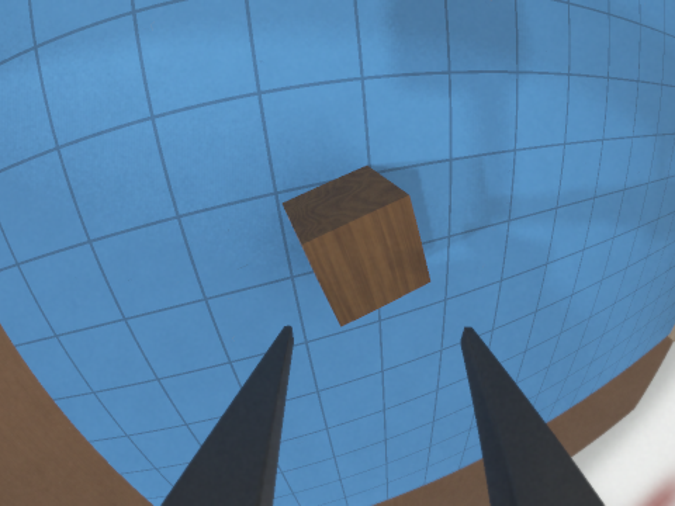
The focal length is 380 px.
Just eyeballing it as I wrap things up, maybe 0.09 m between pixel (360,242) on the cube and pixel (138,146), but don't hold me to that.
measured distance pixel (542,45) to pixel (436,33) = 0.09 m
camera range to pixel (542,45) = 0.21 m
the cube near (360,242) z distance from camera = 0.17 m
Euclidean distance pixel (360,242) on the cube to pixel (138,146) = 0.12 m
